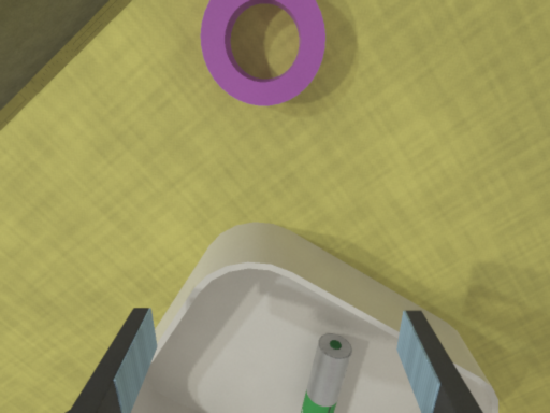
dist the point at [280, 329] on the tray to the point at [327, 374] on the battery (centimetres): 3.8
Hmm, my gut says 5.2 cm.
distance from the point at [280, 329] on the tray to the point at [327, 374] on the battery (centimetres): 3.8
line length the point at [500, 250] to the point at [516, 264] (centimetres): 1.5
